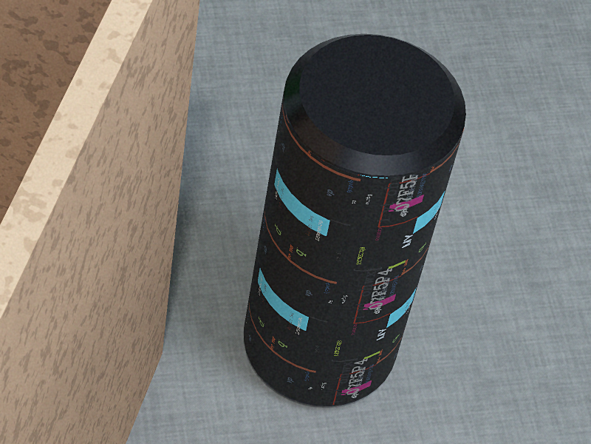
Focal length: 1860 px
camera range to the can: 53.4 centimetres
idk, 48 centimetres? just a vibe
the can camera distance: 53.4 centimetres
